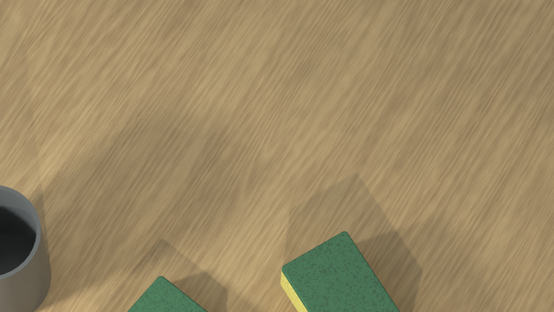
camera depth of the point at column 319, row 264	1.49 meters
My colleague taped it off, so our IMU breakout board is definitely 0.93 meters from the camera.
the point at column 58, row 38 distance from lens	1.6 meters
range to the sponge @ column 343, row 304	1.48 meters
